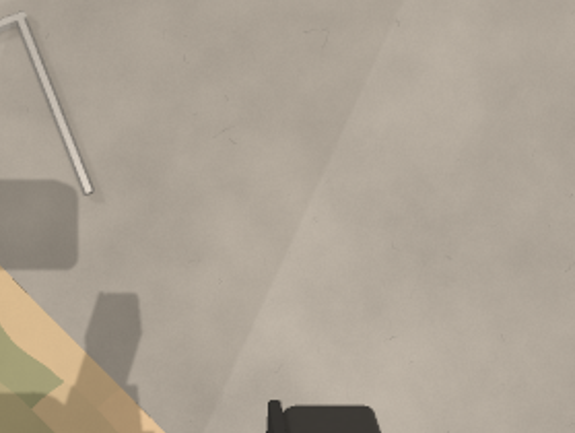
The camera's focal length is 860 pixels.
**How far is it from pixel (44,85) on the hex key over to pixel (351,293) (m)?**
Approx. 0.143 m.

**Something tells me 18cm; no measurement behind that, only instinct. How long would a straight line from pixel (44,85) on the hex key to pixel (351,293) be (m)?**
Approx. 0.143 m.

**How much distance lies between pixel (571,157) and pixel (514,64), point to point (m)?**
Approx. 0.044 m.

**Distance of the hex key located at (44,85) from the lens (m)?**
Approx. 0.326 m.

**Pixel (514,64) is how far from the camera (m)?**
Approx. 0.365 m.

